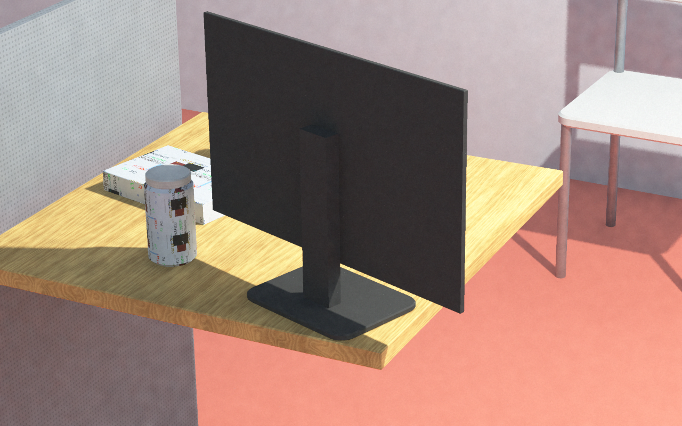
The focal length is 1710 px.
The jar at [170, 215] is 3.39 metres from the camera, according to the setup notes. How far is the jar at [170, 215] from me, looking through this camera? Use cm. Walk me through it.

Distance = 339.0 cm, as given
Answer: 339.0 cm
